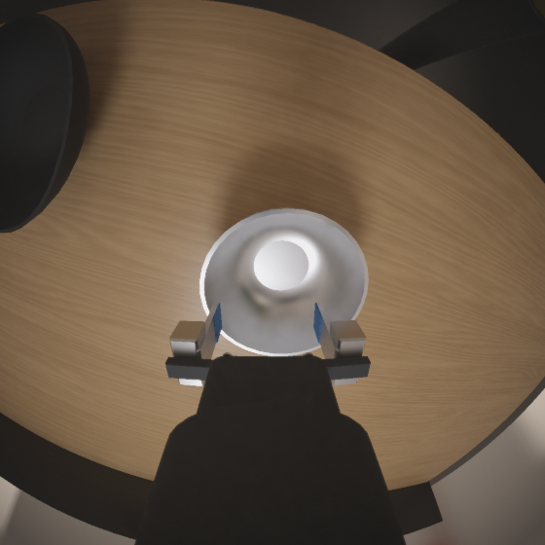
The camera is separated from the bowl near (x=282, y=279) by 23.7 cm.
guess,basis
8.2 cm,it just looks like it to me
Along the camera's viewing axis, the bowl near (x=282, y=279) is 23.7 cm out.
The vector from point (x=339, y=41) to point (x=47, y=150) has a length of 27 cm.
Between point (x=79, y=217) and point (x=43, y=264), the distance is 8.7 cm.
